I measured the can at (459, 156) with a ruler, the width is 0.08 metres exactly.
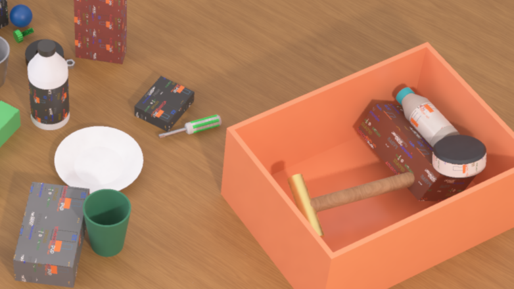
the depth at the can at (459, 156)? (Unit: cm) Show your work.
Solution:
Physical size = 8.0 cm (from the question)
Endpoints: (432, 156), (486, 156)
Size in the image = 486 - 432 = 54 px
Focal length ≈ 1470 px
Depth = focal length × physical size / size in the image = 1470 × 8.0 / 54 = 217.8 cm
